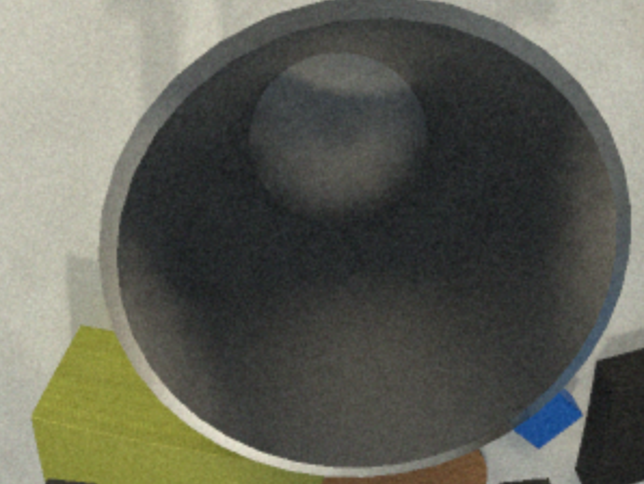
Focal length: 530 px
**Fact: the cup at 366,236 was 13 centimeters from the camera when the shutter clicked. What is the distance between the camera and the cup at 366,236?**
The distance from the camera to the cup at 366,236 is 13 centimeters.

